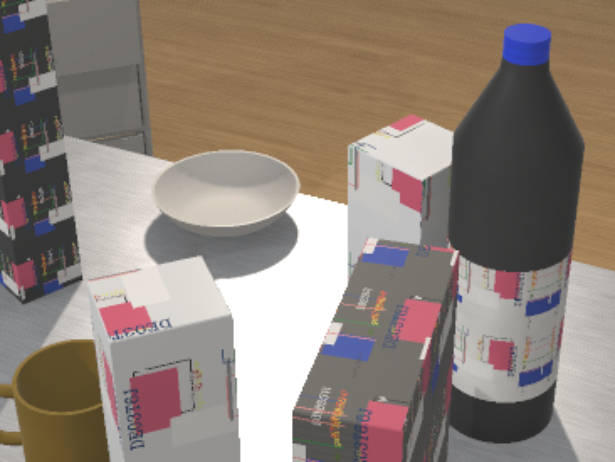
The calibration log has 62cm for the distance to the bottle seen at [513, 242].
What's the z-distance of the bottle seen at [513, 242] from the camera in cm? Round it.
62cm
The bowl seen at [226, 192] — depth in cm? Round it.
~92cm
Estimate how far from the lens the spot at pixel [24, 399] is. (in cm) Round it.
~67cm
